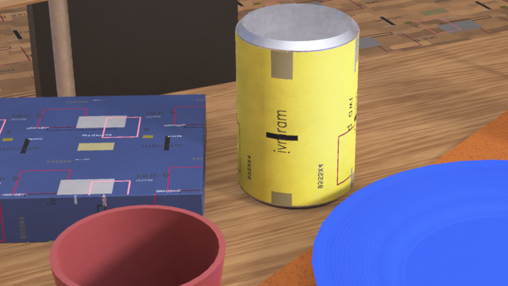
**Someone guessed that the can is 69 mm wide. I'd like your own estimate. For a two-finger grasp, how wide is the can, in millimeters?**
Somewhere near 72 mm.

